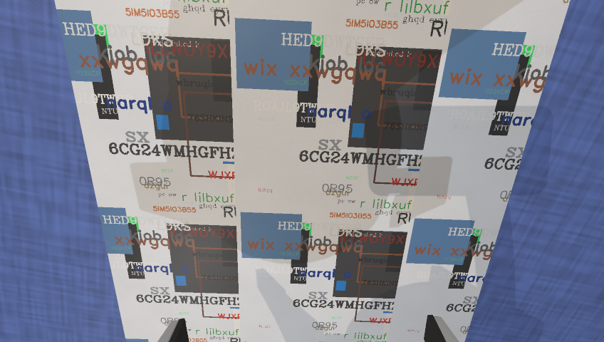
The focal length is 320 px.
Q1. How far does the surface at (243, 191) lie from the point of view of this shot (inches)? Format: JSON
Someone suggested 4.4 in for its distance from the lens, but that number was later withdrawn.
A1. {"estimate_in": 6.4}

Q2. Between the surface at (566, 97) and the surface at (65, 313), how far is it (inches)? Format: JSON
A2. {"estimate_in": 11.4}

